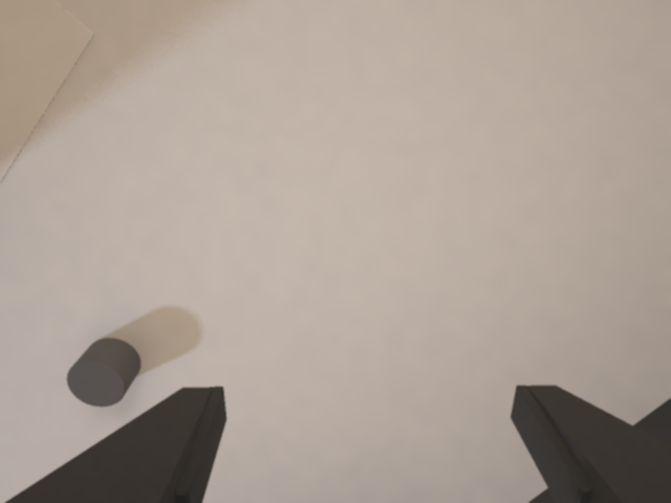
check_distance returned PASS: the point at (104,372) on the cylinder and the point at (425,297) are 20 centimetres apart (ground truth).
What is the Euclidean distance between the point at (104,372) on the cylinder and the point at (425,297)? 20 centimetres.
